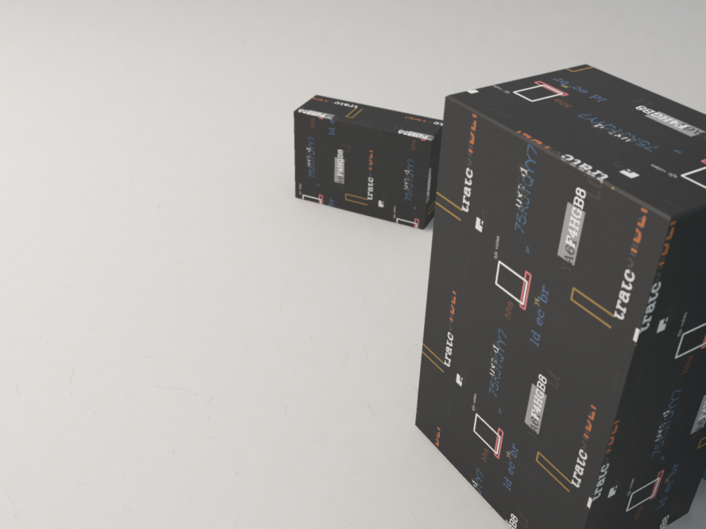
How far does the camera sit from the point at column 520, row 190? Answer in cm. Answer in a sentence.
It's 25.6 cm away.
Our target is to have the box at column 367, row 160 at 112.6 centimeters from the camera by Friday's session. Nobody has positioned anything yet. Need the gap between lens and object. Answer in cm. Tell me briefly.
Close to 49.7 cm.
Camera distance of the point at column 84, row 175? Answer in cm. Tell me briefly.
Roughly 55.7 cm from the viewpoint.
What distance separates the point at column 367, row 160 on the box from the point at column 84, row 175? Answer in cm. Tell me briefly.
Looks like 20.4 cm.
